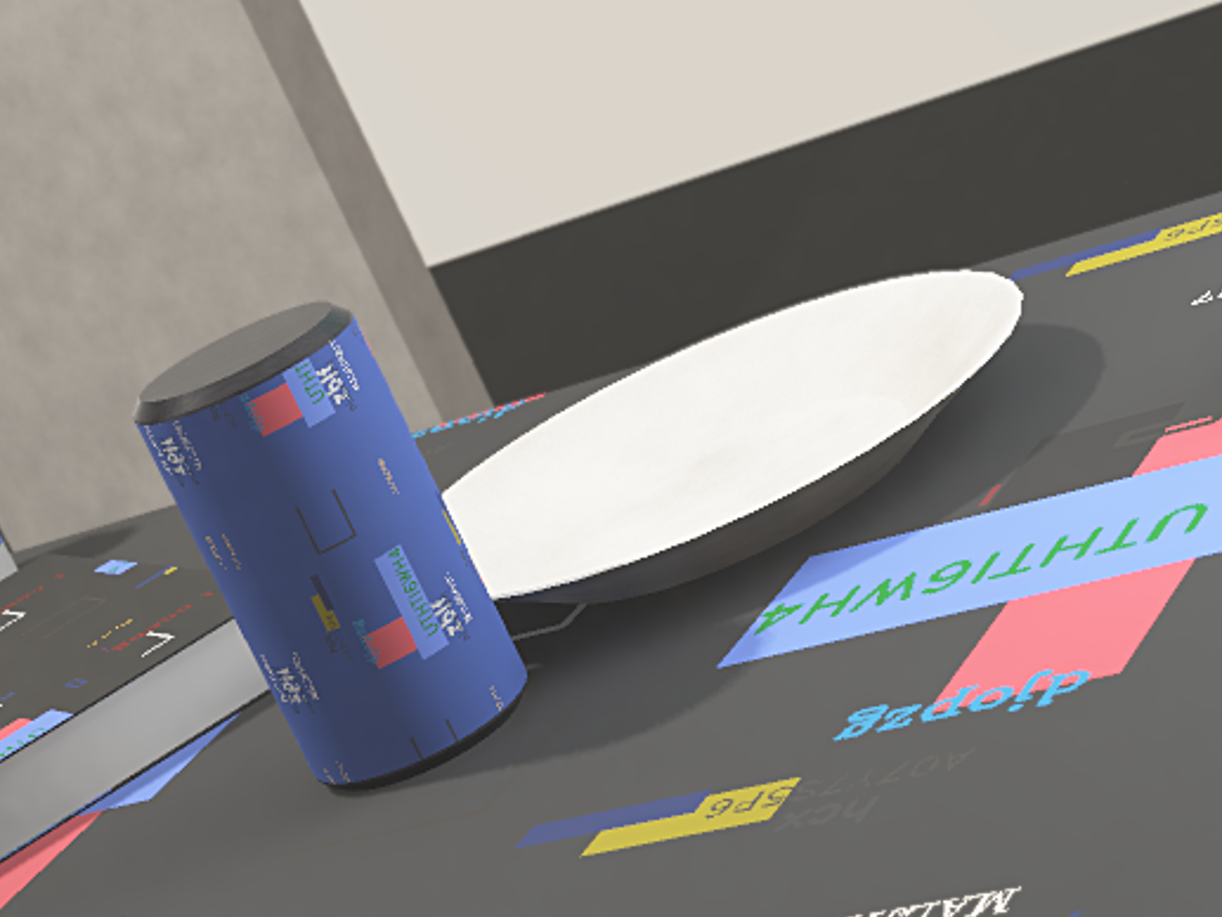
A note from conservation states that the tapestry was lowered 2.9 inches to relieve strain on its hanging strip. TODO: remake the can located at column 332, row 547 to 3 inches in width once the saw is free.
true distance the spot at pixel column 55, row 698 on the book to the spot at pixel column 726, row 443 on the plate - 8.9 inches
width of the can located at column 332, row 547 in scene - 2.5 inches
